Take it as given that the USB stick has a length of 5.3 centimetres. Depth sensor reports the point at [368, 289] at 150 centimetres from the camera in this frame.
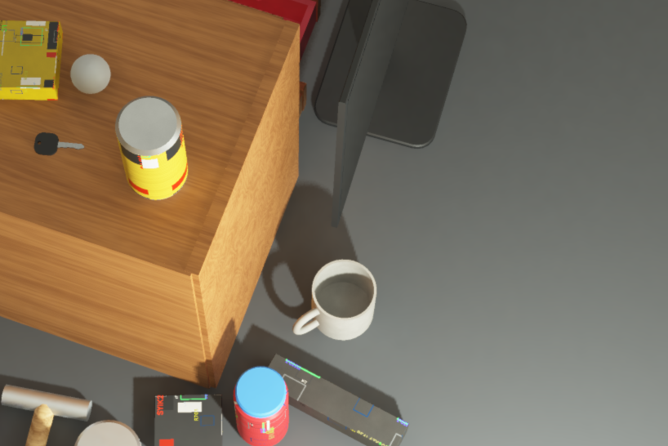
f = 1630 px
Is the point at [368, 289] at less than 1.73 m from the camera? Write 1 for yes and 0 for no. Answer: 1
